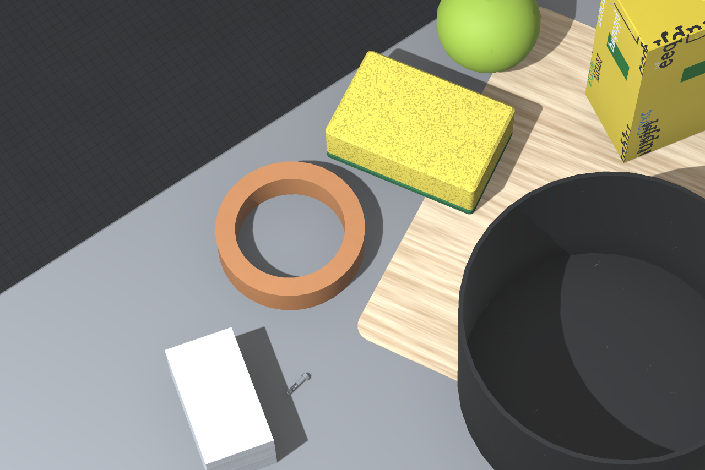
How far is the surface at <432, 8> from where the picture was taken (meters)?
2.53 m

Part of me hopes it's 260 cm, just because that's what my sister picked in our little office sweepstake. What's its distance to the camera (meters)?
2.53 m

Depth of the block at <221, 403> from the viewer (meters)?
1.35 m

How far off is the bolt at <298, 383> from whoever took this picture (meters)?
1.4 m

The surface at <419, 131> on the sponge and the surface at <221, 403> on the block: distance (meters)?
0.24 m

